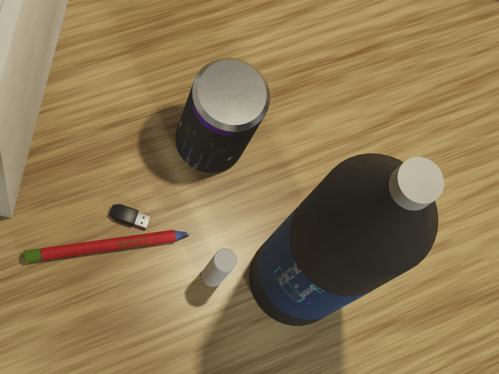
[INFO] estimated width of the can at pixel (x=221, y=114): 6 cm
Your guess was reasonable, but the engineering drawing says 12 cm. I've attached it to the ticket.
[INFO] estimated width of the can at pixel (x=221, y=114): 12 cm
